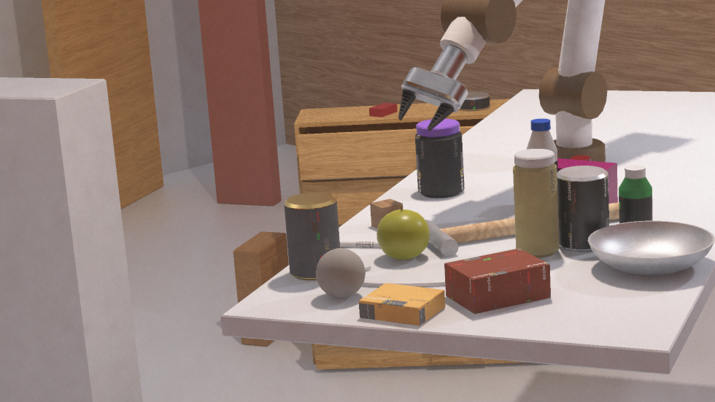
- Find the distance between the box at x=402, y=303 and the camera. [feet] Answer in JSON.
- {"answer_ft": 6.3}
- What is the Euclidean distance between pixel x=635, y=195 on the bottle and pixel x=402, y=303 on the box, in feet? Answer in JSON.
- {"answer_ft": 1.5}
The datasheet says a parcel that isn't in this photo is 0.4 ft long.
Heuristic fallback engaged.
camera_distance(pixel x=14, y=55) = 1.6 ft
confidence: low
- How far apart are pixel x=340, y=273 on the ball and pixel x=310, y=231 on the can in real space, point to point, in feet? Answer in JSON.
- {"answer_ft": 0.4}
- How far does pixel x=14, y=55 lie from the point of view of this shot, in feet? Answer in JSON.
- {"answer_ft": 18.2}
